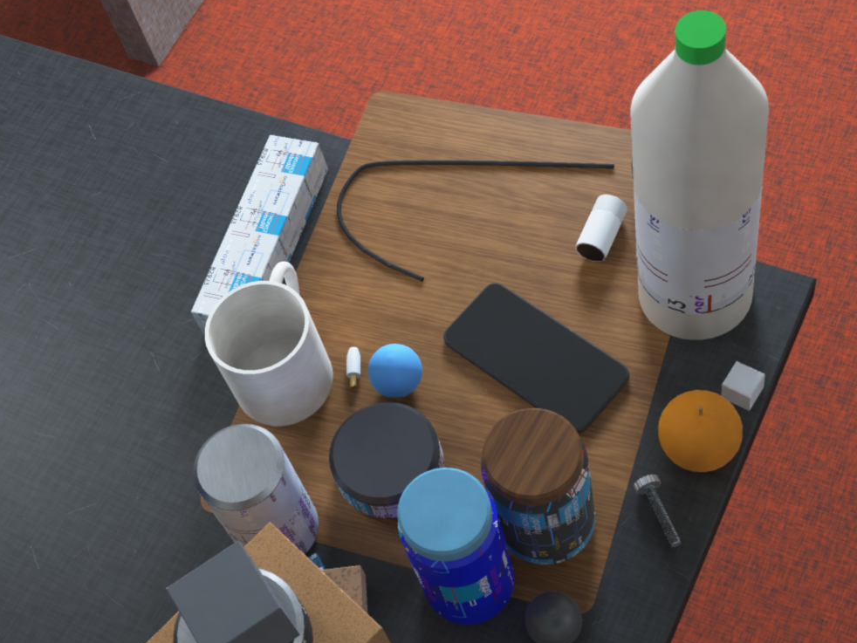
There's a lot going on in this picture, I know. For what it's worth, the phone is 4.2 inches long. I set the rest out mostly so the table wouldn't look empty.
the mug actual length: 3.5 inches
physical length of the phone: 4.2 inches
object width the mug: 2.3 inches
